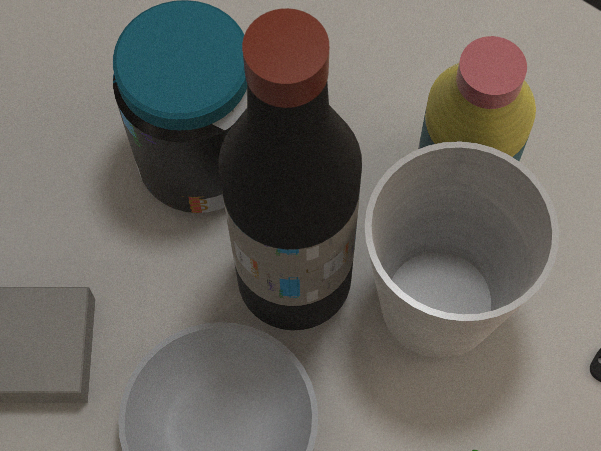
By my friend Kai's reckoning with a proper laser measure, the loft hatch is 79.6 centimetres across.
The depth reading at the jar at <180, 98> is 53.3 centimetres.
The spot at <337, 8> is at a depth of 67.9 centimetres.
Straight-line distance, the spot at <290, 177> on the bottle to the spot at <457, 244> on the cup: 17.5 centimetres.
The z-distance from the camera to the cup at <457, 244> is 60.6 centimetres.
